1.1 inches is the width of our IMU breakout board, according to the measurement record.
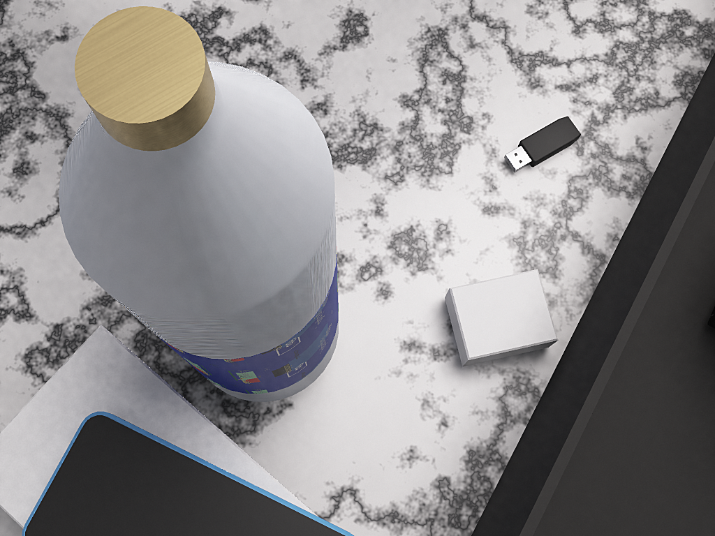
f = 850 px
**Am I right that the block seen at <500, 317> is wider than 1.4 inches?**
yep

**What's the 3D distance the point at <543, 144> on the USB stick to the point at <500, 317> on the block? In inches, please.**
4.7 inches

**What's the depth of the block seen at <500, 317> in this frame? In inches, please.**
18.6 inches

